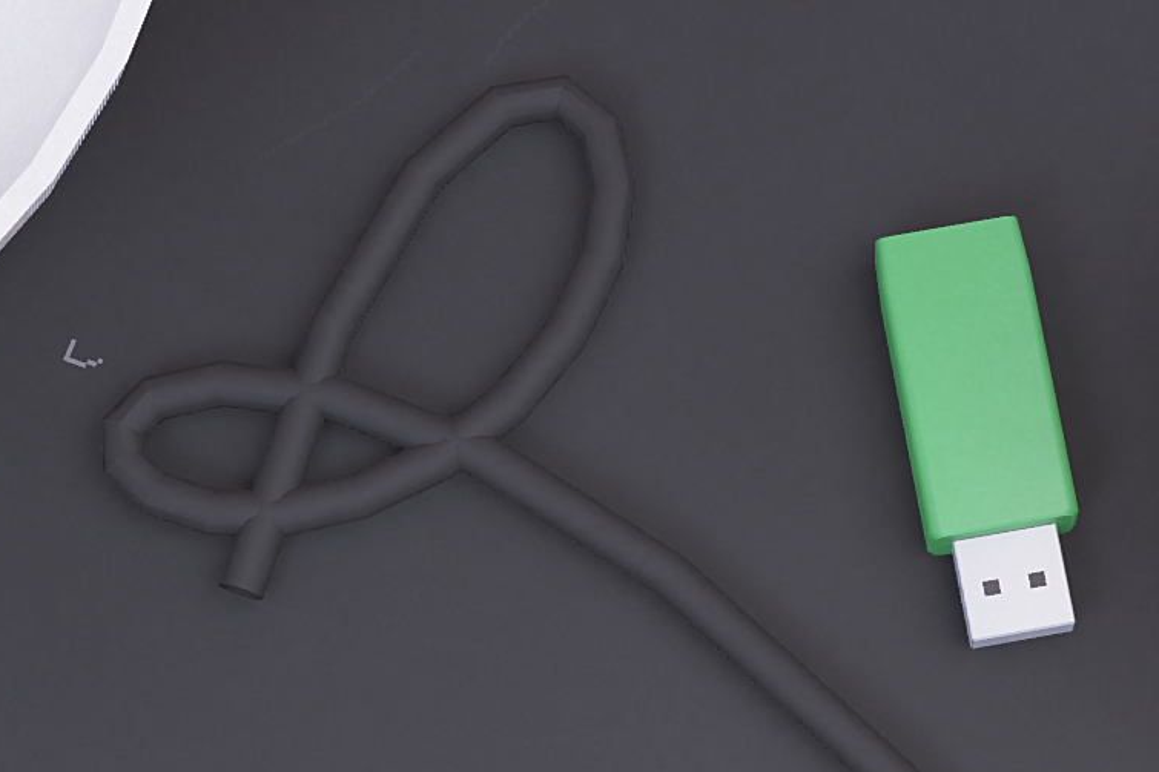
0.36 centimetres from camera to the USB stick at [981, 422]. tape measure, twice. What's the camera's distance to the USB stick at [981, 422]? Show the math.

0.36 centimetres can't be right, so I'll go by the picture.
Physical span ≈ 4.9 cm
Endpoints: (944, 227), (1023, 639)
Apparent span = √((1023 − 944)² + (639 − 227)²) = 420 px
Focal length ≈ 3810 px
Distance from the camera = focal length × physical span ÷ apparent span = 3810 × 4.9 ÷ 420 = 44.5 cm
